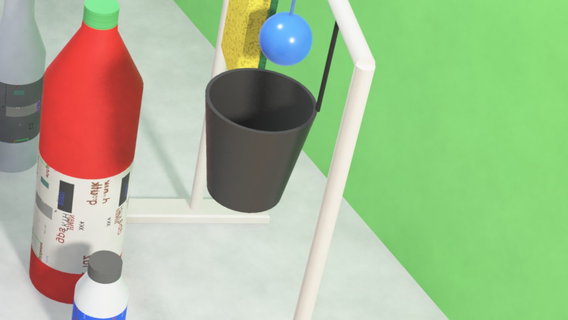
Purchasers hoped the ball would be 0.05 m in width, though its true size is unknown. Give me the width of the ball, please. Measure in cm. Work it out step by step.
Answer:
Distance ≈ 103.1 cm
Edges: (259, 38), (312, 38)
Size in pixels = 312 - 259 = 53 px
Focal length ≈ 1310 px
True size = distance × size in pixels / focal length = 103.1 × 53 / 1310 = 4.2 cm
